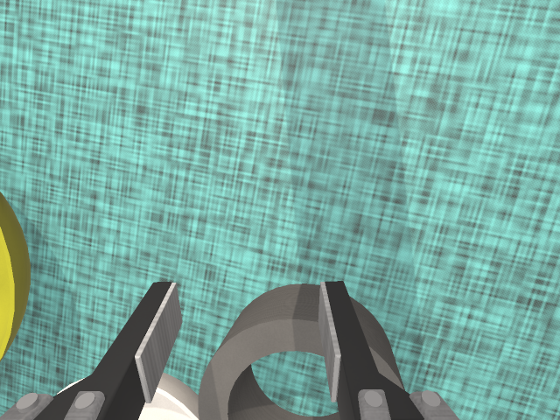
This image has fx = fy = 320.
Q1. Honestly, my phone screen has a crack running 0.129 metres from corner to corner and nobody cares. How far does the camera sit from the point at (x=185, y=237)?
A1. 0.21 metres

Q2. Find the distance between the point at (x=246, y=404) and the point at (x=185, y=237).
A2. 0.109 metres

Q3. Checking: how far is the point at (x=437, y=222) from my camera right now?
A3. 0.184 metres

